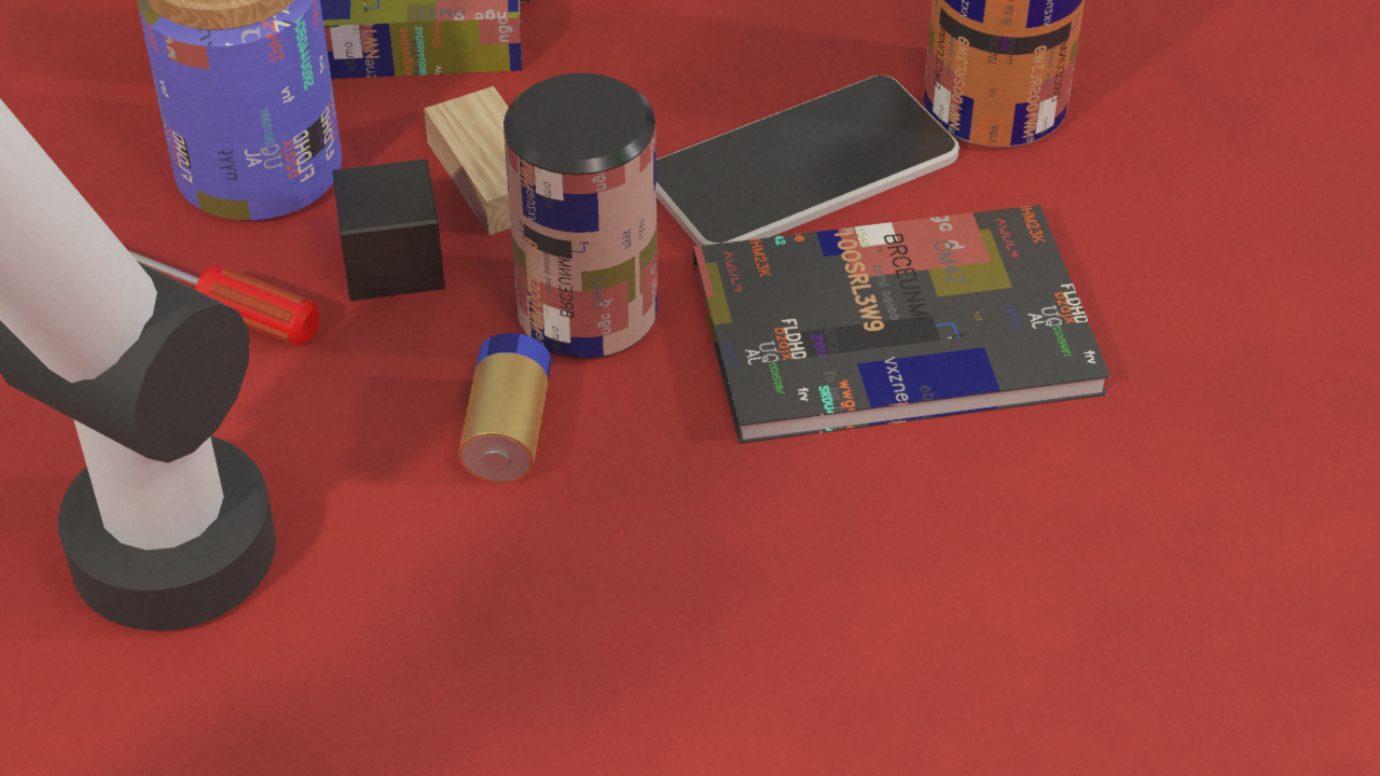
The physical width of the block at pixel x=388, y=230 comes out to 4.5cm.
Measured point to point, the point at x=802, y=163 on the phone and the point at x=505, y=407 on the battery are 23.3cm apart.
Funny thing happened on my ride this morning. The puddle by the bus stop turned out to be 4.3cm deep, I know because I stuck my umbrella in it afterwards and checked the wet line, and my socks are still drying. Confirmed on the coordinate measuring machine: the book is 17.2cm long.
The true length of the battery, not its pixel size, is 6.8cm.
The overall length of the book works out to 17.2cm.
